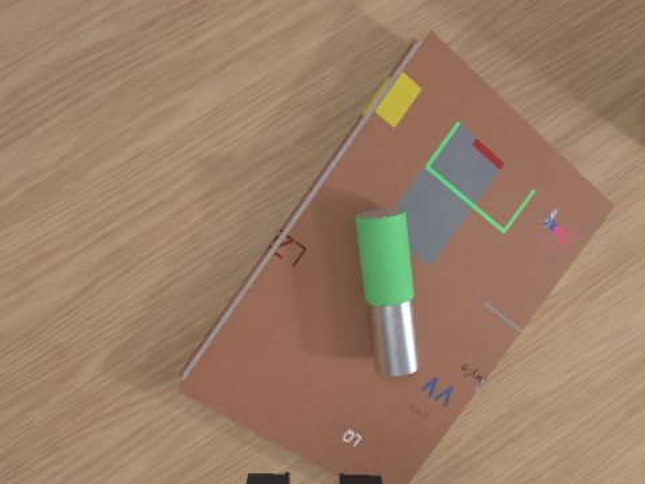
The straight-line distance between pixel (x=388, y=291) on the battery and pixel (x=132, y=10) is 0.15 m.
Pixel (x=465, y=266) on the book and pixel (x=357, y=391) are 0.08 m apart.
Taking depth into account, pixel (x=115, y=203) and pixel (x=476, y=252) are 0.17 m apart.
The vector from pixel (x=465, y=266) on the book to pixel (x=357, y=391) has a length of 0.08 m.
